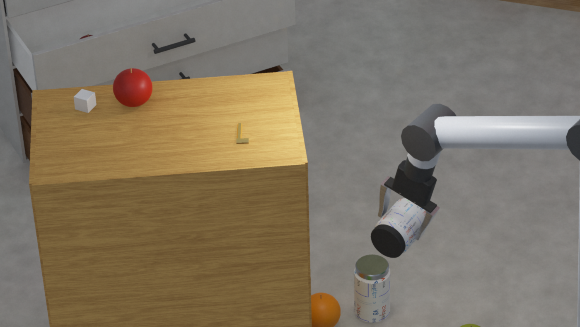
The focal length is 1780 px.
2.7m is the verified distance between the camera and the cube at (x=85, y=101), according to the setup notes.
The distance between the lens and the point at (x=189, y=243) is 2.67m.
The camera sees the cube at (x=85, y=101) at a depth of 2.7m.
